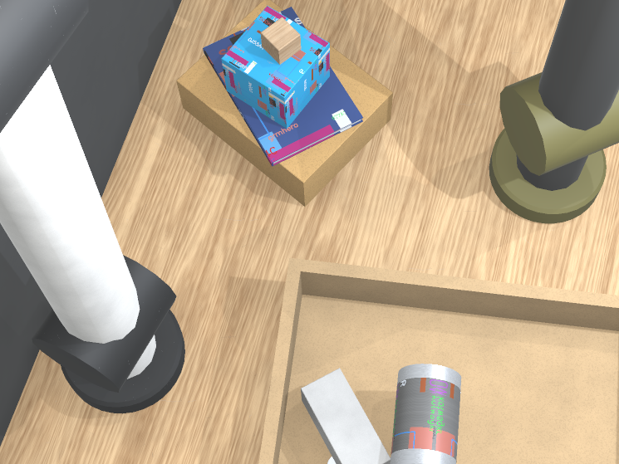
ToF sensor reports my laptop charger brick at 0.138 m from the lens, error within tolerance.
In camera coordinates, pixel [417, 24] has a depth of 1.443 m.
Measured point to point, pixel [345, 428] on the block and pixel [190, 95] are 0.428 m apart.
